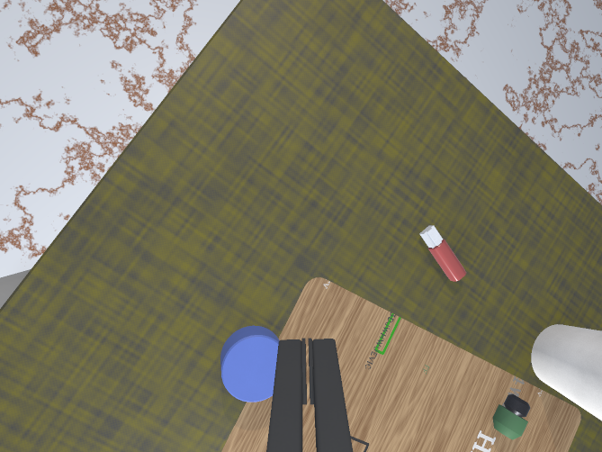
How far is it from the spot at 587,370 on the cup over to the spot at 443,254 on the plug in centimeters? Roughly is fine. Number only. 14
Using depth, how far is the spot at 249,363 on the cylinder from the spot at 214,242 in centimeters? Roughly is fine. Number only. 9
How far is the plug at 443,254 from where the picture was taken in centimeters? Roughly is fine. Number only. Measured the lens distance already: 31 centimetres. 31
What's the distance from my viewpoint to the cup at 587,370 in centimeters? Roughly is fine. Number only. 29
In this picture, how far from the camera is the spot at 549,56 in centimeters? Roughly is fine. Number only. 111
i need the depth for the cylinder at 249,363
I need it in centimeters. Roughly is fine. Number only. 26
